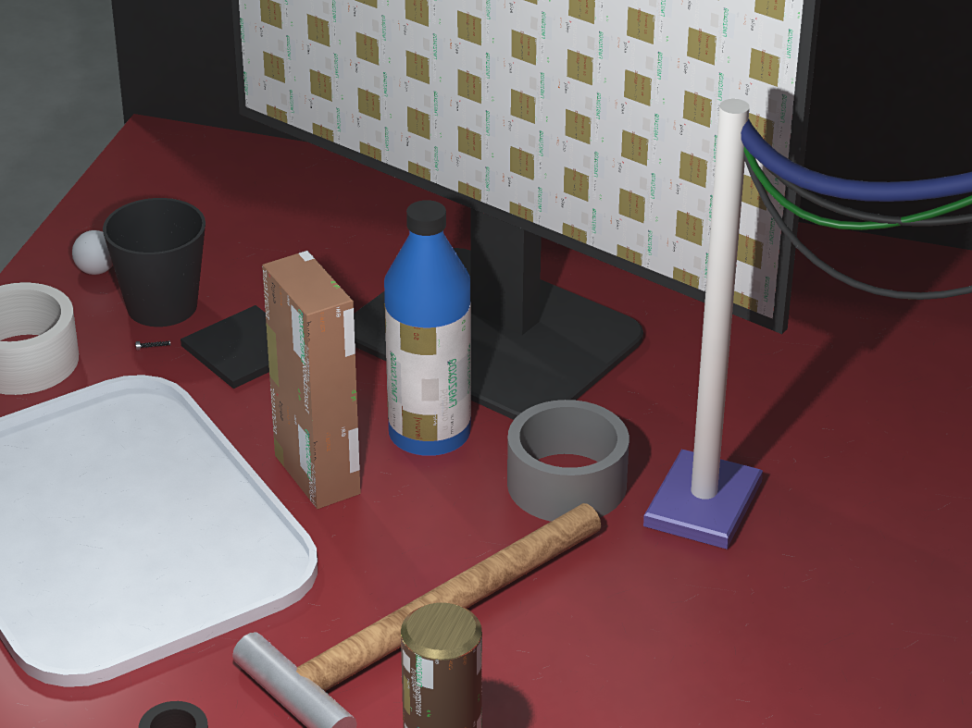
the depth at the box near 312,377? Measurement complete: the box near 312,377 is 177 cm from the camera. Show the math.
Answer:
Distance from the camera = 177.0 cm (as stated)
There's nothing to calculate: the depth is 177.0 cm.
